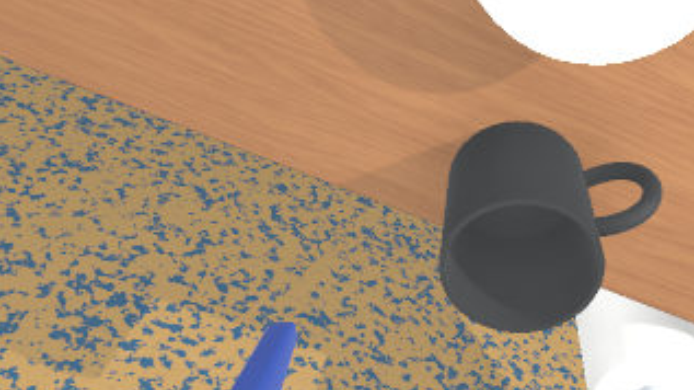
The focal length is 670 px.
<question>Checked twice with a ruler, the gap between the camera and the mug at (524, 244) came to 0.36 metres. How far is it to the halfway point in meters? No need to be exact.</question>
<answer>0.18</answer>
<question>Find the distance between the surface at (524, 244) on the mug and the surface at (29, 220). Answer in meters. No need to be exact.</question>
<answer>0.5</answer>
